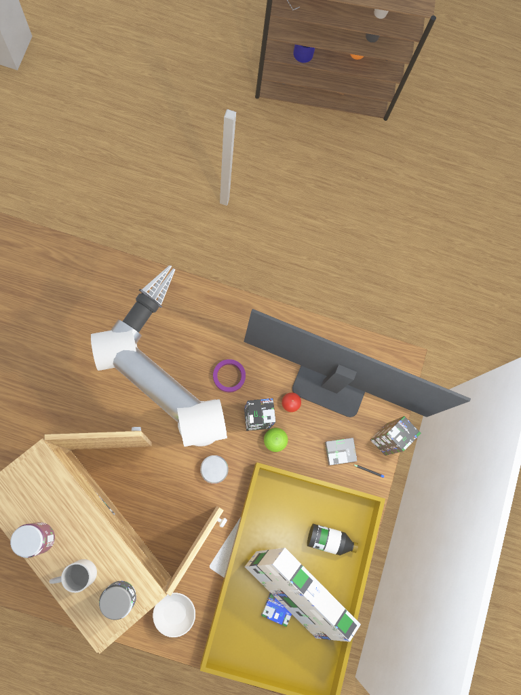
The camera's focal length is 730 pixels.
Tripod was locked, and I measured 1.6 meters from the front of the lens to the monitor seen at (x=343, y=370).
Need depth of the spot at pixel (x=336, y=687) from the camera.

It's 1.63 meters away.

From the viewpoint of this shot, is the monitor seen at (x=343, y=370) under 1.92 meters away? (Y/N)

Y

